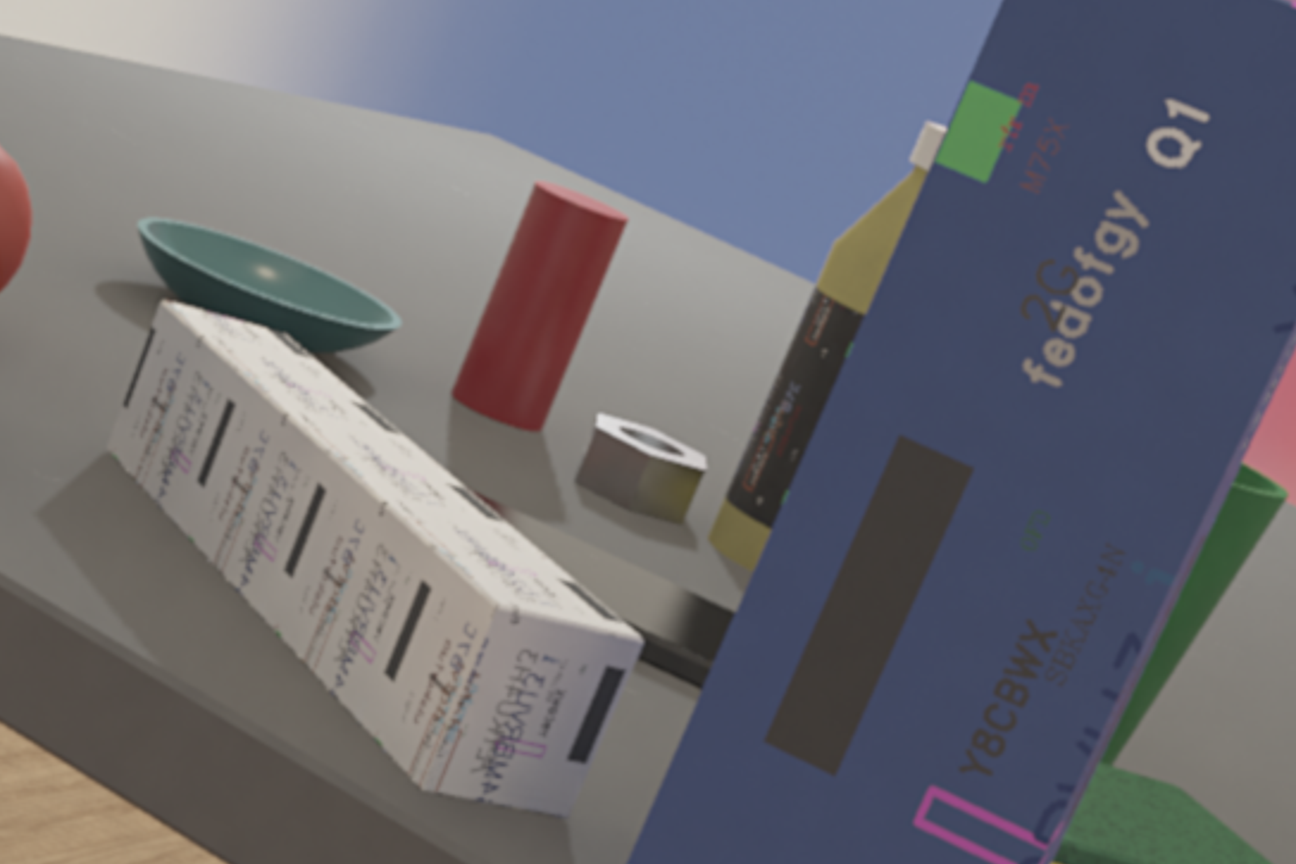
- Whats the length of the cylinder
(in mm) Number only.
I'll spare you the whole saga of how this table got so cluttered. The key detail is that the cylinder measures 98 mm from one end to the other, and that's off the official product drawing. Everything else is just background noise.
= 98
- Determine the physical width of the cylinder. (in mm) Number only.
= 41
